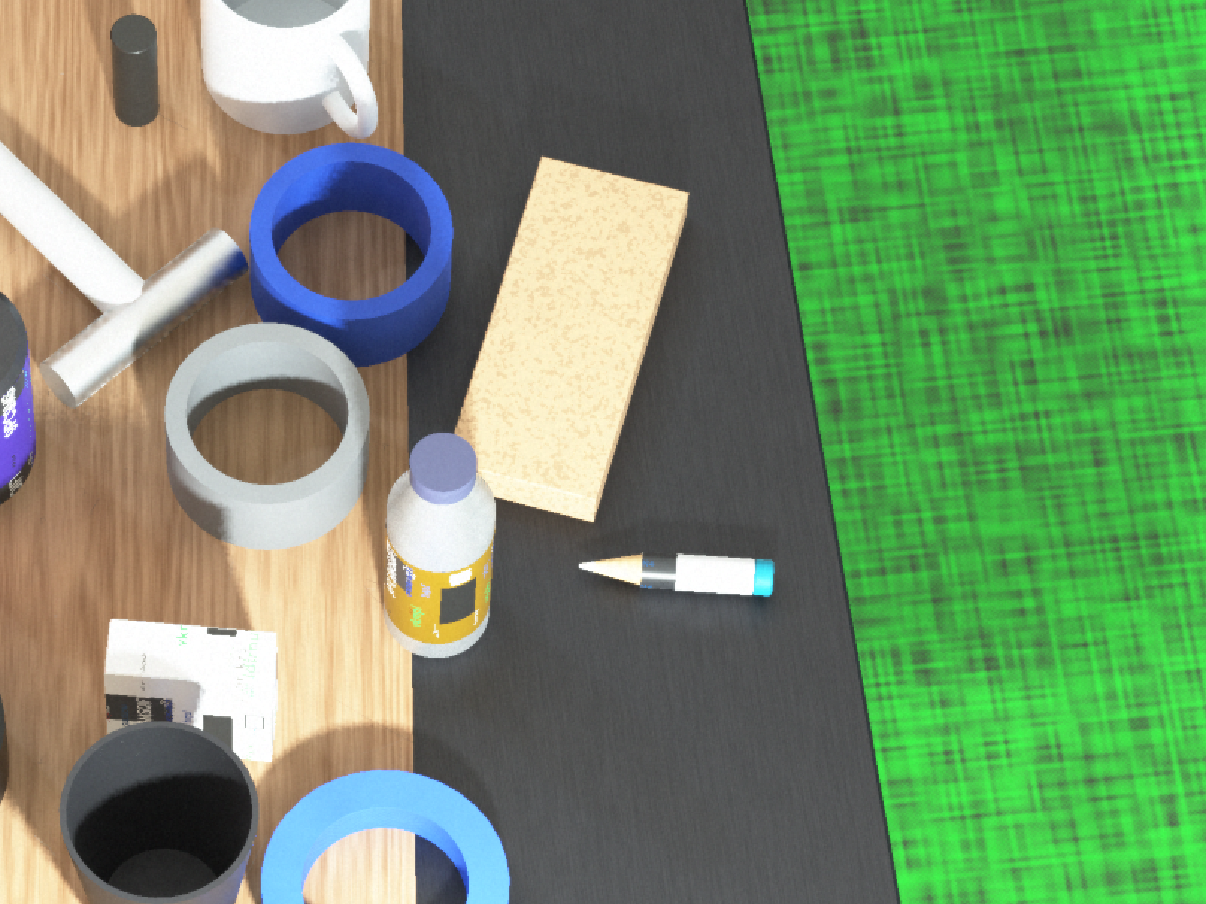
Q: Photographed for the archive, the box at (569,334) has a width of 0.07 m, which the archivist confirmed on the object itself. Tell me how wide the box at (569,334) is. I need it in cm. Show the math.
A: Physical size = 7.0 cm (your figure)
Answer: 7.0 cm
